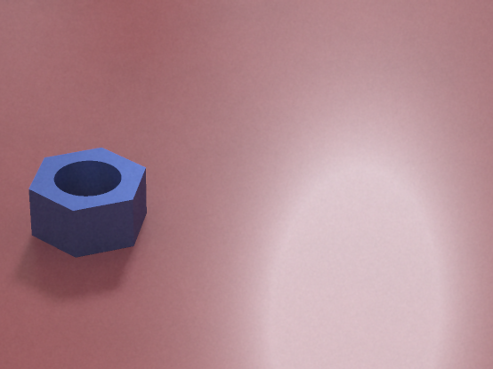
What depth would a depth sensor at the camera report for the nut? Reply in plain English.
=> It's 62.2 centimeters away.
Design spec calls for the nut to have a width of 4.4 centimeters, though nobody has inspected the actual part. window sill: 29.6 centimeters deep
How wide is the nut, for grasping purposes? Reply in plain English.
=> Probably around 4.3 centimeters.
